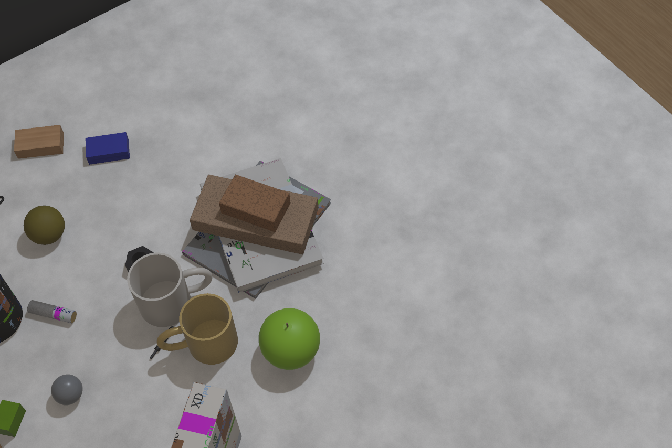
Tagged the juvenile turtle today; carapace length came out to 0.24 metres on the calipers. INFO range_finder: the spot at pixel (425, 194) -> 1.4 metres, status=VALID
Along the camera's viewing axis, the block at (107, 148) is 1.43 metres out.
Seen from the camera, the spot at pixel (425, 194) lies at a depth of 1.4 metres.
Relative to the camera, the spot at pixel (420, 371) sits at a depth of 1.25 metres.
